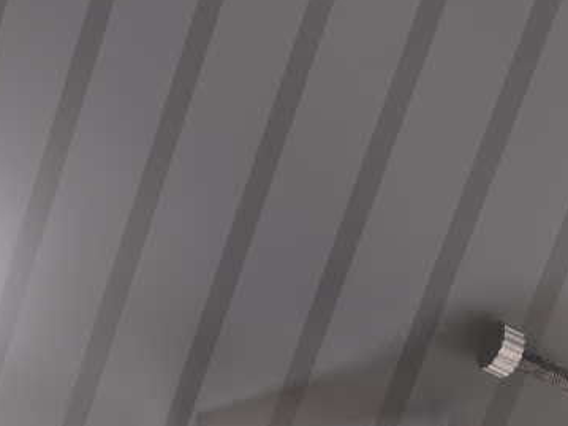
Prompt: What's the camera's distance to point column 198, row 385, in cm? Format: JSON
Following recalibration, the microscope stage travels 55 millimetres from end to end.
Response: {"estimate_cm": 15.5}

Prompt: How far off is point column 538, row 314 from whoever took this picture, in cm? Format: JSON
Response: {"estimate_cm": 15.2}

